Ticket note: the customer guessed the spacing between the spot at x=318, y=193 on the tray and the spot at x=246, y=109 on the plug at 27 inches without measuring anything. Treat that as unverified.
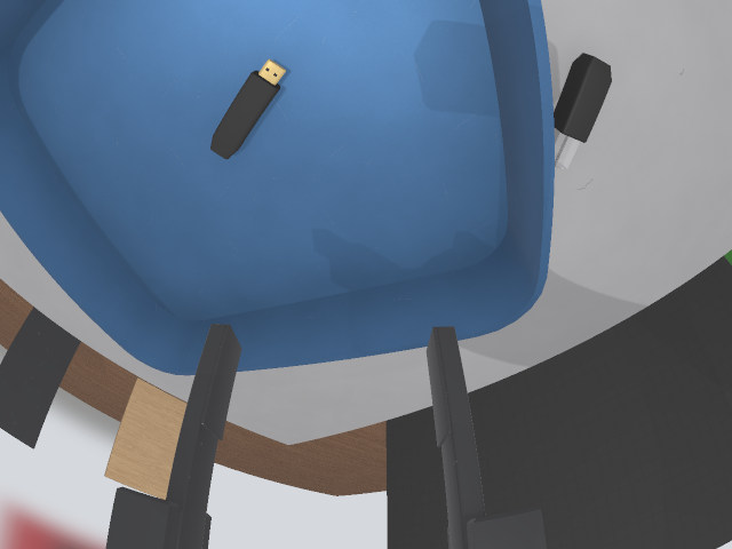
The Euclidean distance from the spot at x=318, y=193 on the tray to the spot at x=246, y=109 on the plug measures 2 inches.
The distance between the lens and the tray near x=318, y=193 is 5.7 inches.
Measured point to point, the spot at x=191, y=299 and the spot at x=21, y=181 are 5.2 inches apart.
